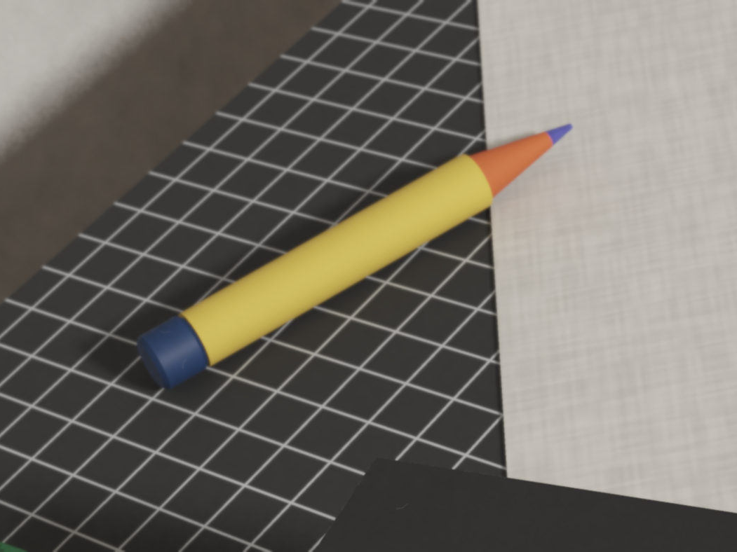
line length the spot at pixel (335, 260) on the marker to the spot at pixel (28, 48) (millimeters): 285
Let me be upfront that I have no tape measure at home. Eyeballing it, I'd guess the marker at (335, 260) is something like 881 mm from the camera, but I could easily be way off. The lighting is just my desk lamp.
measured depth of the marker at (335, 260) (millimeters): 540
